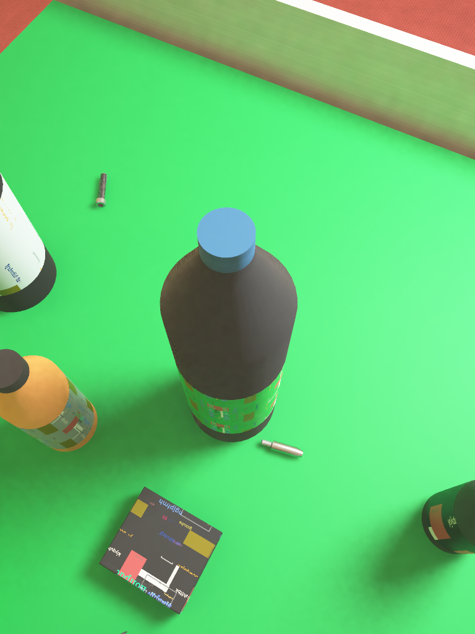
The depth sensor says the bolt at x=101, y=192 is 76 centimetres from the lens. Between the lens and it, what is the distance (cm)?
76 centimetres

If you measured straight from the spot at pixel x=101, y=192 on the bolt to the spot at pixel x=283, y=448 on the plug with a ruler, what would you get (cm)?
42.9 centimetres

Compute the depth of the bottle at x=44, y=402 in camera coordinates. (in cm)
49.5 centimetres

